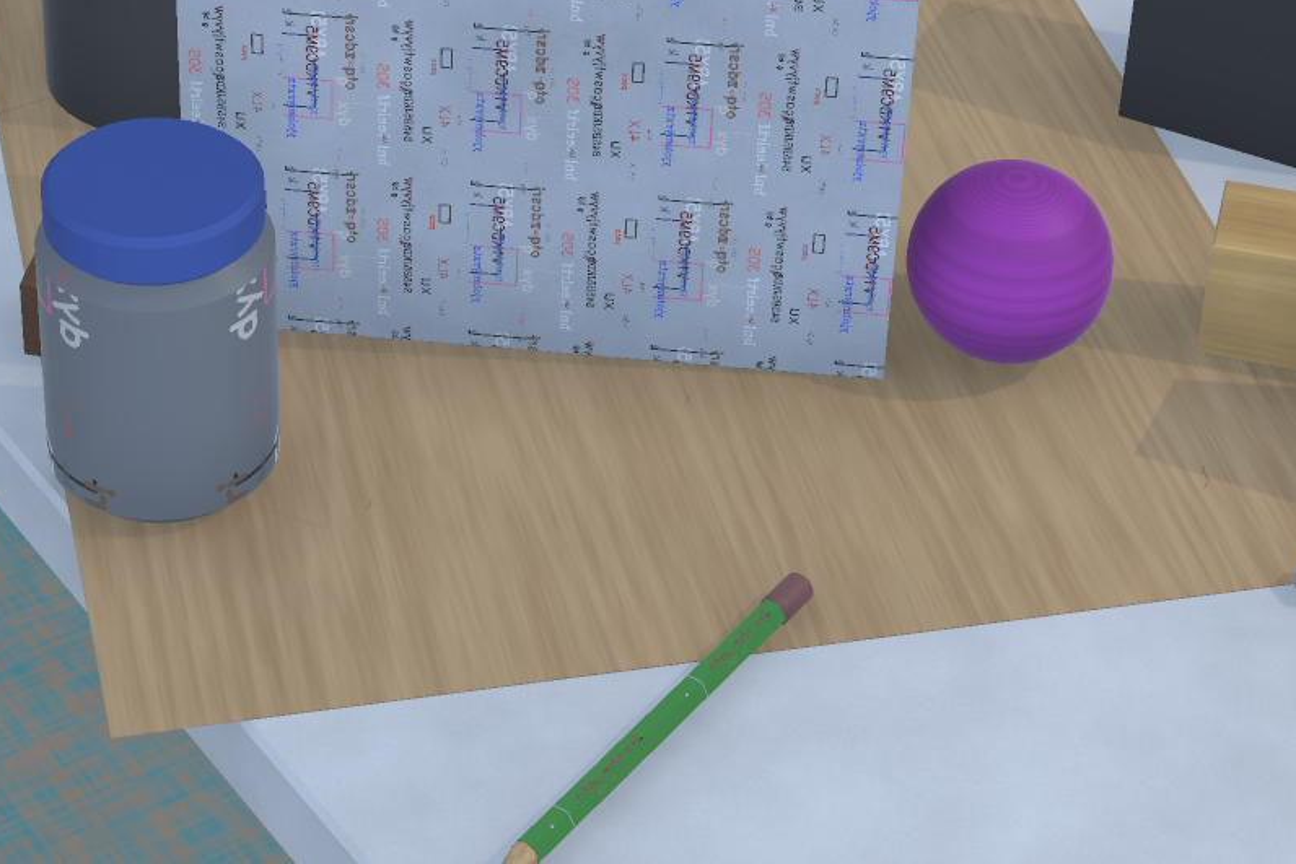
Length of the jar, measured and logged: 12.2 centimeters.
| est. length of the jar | 12.2 centimeters |
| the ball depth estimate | 119.9 centimeters |
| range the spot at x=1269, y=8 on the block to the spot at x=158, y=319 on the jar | 42.1 centimeters |
